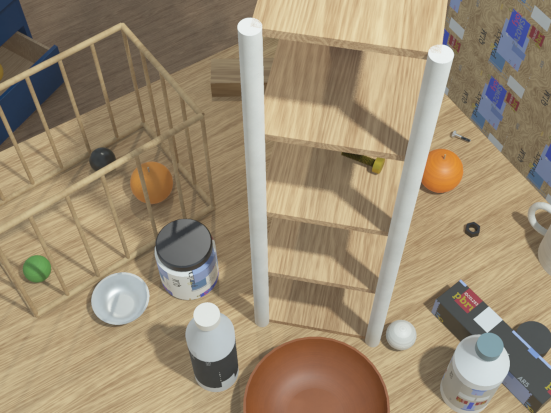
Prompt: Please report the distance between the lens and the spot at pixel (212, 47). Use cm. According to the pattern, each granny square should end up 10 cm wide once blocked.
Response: roughly 258 centimetres

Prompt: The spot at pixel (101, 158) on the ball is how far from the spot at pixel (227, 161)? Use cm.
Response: roughly 18.8 centimetres

